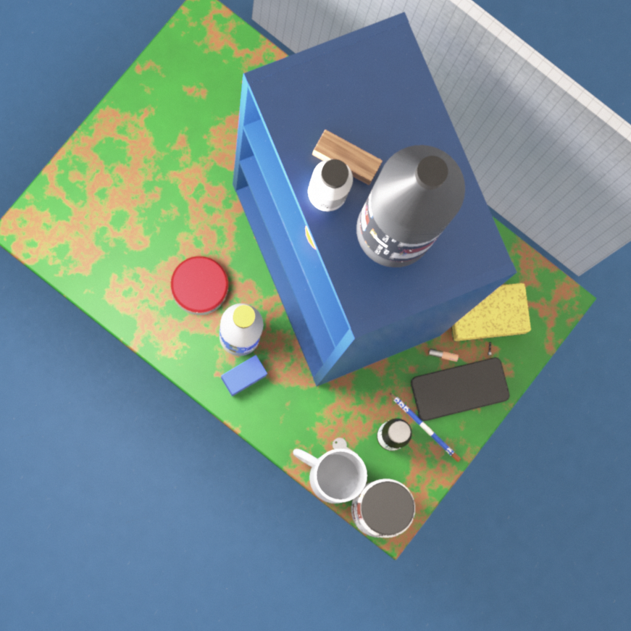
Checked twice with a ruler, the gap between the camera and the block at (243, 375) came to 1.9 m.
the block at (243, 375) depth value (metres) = 1.9
